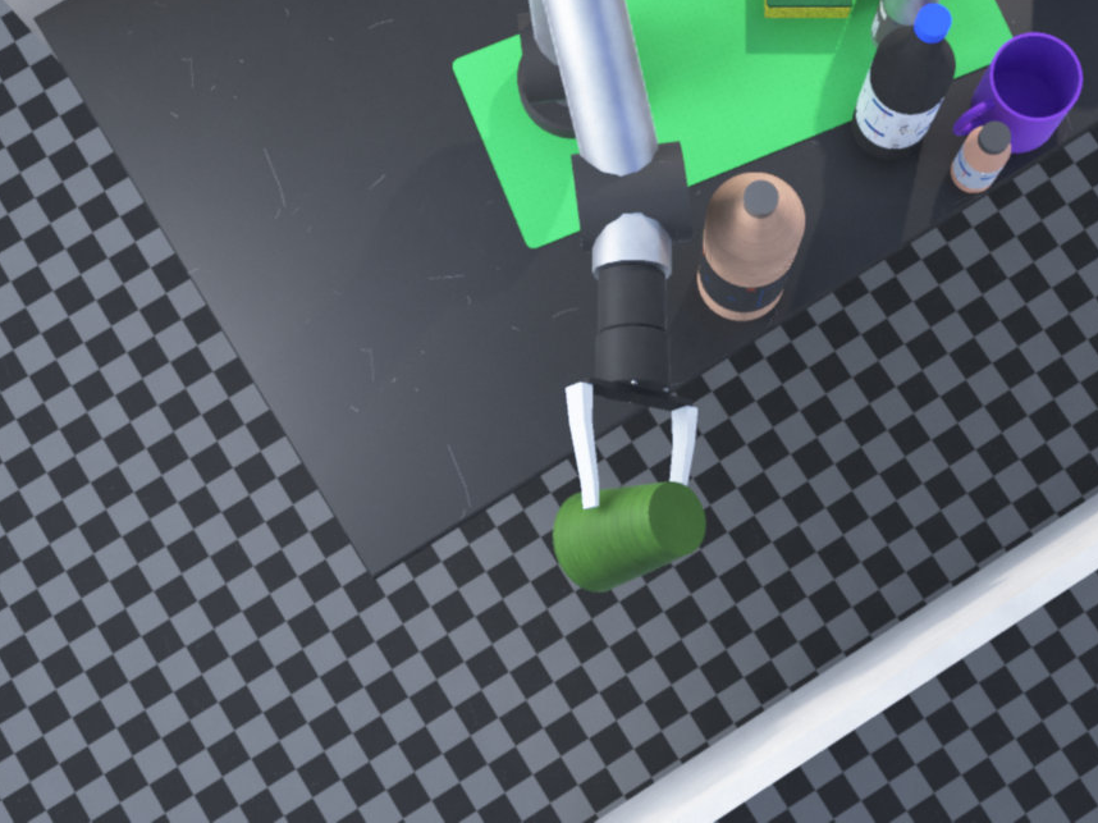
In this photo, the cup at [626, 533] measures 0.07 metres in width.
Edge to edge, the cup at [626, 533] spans 0.07 metres.
